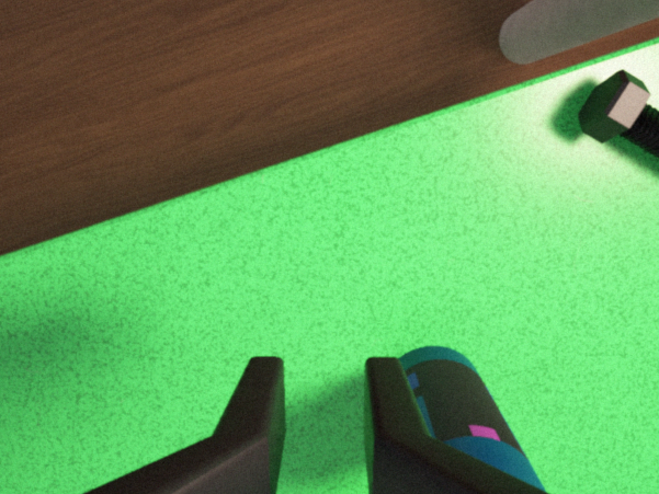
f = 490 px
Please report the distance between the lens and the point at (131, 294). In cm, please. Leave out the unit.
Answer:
23.6
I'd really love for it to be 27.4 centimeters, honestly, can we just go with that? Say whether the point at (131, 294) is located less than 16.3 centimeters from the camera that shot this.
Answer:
Nope
